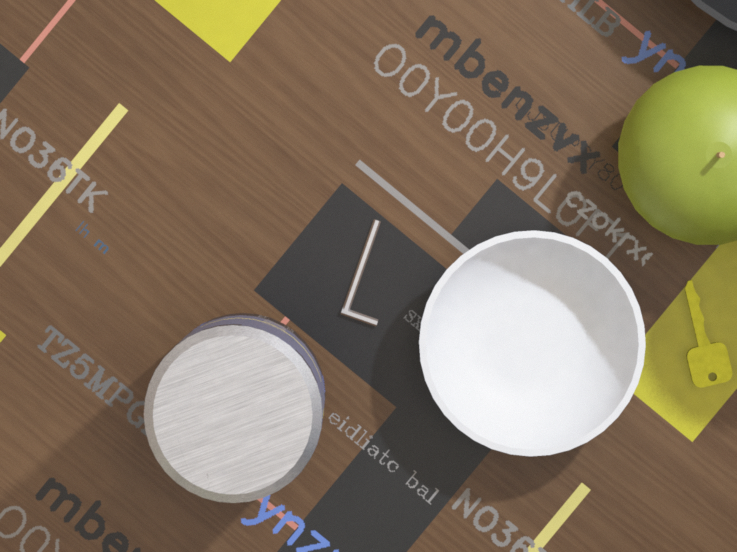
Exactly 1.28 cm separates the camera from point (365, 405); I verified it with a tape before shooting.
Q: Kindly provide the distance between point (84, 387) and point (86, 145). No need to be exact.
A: Around 0.11 meters
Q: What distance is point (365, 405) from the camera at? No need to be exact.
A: It looks closer to 1.28 meters, so I'd double-check that 1.28 cm.
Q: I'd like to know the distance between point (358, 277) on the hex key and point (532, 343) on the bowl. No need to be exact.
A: Around 0.08 meters
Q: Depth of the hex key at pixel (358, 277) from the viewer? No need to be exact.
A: Around 1.27 meters
